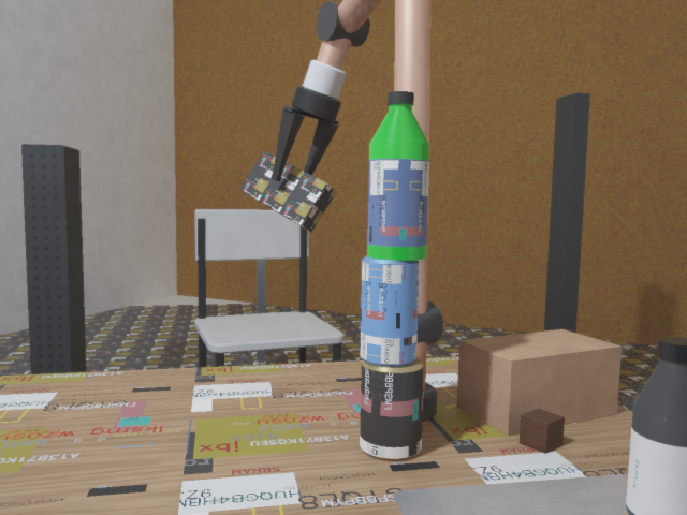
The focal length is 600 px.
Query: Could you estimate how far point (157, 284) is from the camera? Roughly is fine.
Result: 500 centimetres.
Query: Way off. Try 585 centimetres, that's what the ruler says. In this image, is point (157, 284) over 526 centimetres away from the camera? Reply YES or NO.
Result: YES
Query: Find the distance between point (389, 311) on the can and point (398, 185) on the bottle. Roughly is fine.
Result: I get 16 centimetres.
